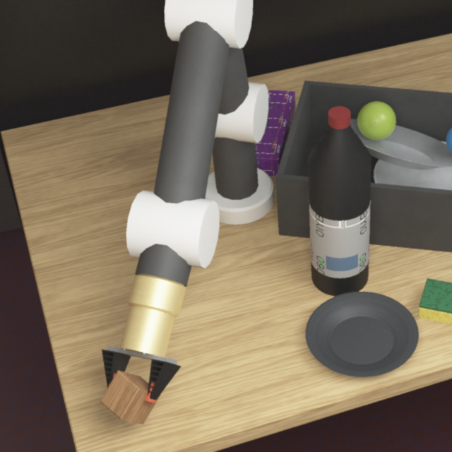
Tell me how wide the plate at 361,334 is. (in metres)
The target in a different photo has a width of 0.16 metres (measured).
0.16

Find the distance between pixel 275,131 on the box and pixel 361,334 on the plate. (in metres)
0.46

